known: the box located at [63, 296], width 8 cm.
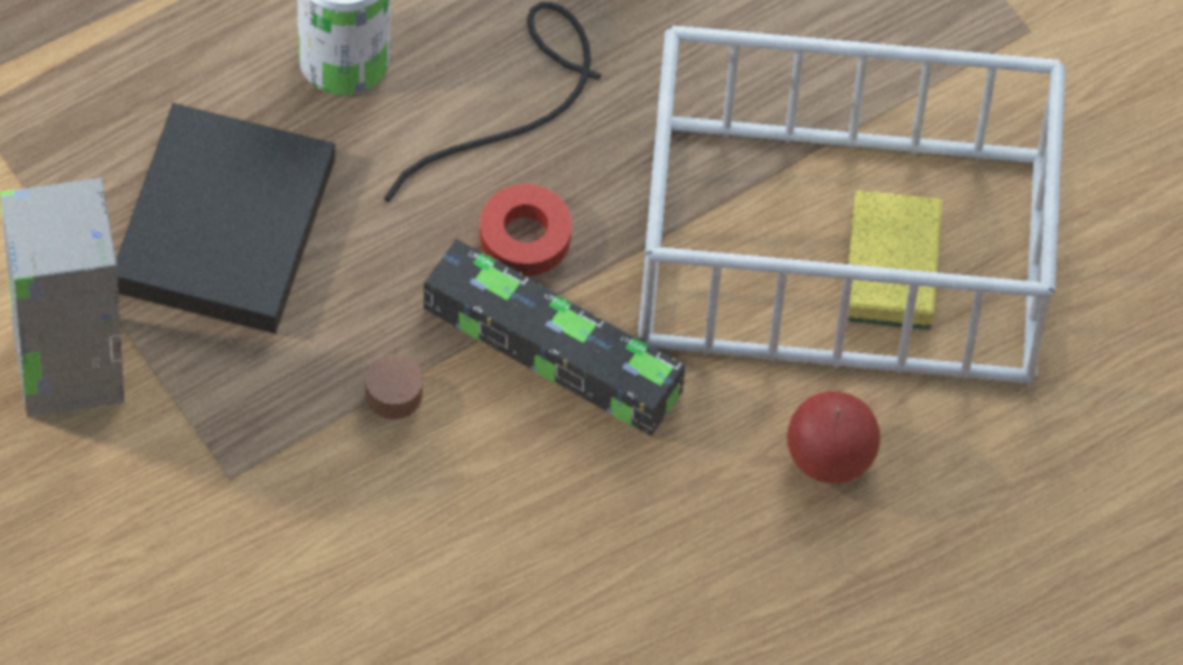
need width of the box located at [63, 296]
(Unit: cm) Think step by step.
Physical span ≈ 8.0 cm (given)
Answer: 8.0 cm
